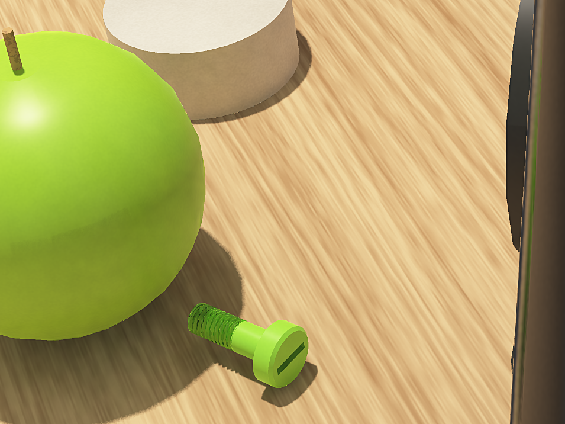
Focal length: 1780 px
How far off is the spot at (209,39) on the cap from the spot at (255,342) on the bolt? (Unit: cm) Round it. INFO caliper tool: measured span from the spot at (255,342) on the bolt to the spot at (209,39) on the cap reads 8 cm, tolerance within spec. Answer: 8 cm
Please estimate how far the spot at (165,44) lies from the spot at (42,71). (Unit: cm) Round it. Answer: approximately 7 cm
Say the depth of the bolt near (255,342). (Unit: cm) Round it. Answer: approximately 30 cm
